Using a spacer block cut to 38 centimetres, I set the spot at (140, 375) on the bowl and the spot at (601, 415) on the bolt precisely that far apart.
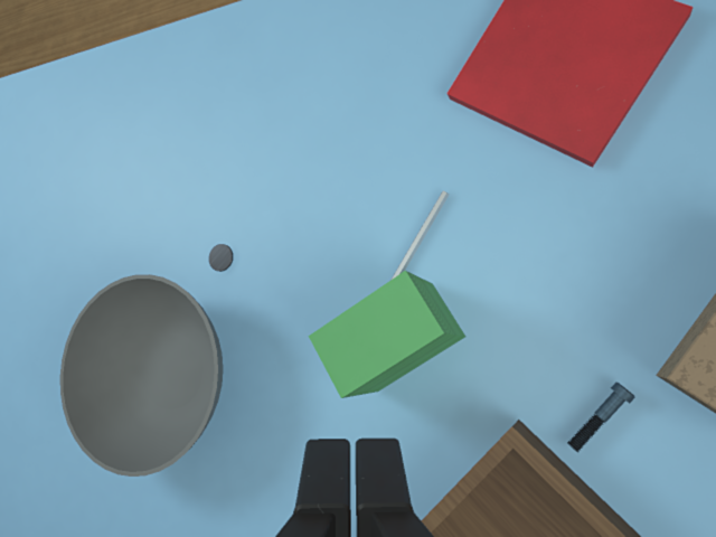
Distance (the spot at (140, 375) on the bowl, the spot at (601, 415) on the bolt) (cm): 38
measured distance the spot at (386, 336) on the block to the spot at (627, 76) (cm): 24.2
